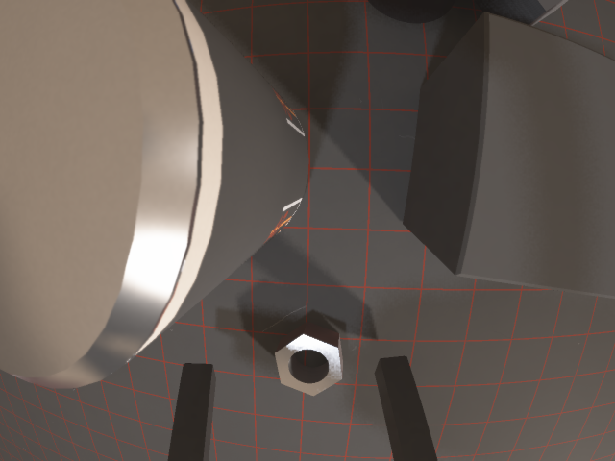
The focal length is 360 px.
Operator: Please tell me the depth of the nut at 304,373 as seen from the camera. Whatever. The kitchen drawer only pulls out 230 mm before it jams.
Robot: Approximately 145 mm.
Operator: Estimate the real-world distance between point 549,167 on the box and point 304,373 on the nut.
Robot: Approximately 123 mm.
